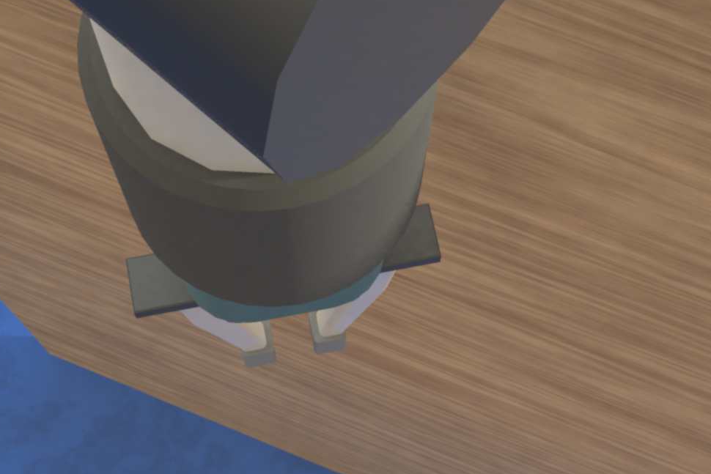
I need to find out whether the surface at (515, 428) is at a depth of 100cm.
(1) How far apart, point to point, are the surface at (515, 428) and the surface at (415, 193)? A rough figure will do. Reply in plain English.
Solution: The Euclidean distance from the surface at (515, 428) to the surface at (415, 193) measures 62cm.
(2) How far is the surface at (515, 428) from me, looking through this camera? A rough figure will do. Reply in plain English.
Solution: The scene depth at the surface at (515, 428) is 89cm.
